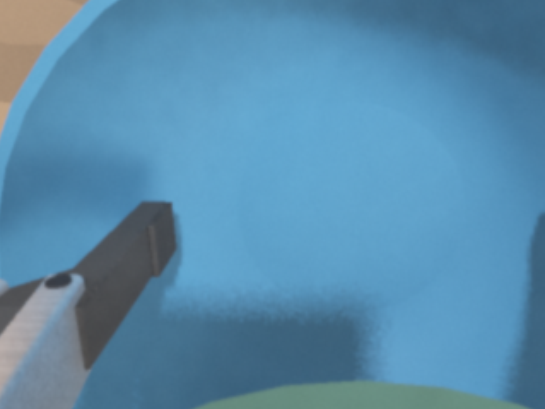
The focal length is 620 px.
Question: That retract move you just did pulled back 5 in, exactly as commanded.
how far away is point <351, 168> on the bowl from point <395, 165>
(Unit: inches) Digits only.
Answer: 0.5

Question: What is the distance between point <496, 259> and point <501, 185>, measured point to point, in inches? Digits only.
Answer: 0.9

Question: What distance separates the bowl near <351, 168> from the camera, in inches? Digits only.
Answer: 6.6

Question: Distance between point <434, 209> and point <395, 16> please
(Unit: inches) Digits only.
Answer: 2.2

